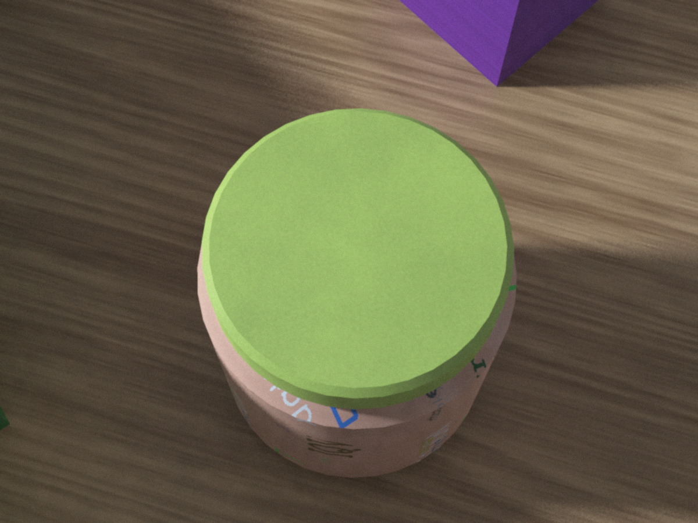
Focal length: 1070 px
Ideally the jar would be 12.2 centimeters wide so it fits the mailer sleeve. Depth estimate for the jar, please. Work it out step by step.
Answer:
Physical span ≈ 8.0 cm
Edges: (206, 220), (494, 356)
Apparent span = √((494 − 206)² + (356 − 220)²) = 318 px
Depth = focal length × physical span / apparent span = 1070 × 8.0 / 318 = 26.9 cm
